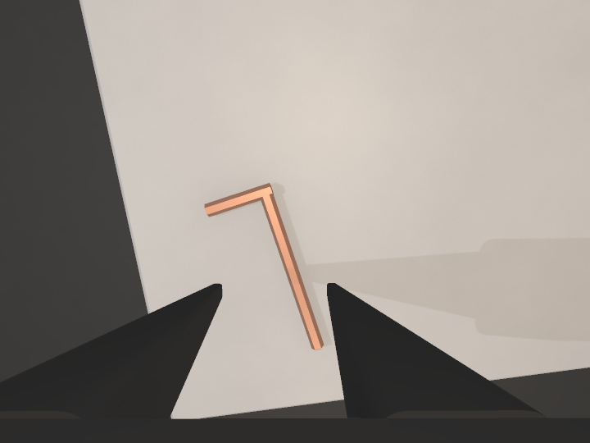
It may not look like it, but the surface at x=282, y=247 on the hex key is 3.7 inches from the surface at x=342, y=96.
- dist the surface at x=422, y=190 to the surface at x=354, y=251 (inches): 2.1
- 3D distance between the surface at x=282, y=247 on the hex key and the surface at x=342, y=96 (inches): 3.7
